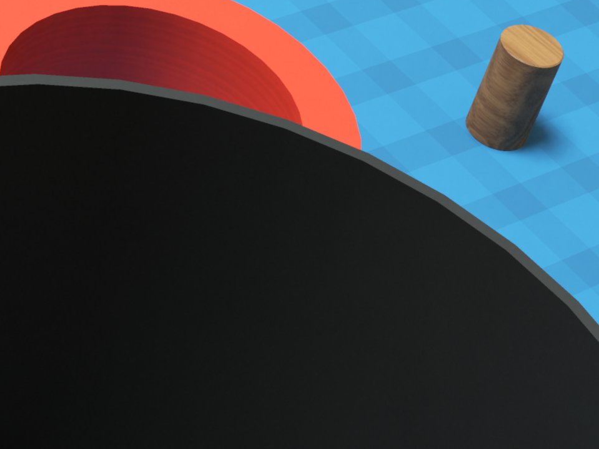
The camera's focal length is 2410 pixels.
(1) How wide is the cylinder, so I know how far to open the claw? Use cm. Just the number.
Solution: 1.8
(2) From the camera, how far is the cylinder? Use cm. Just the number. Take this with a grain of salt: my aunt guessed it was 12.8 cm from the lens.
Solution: 66.9
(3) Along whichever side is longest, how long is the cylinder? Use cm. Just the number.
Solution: 3.6
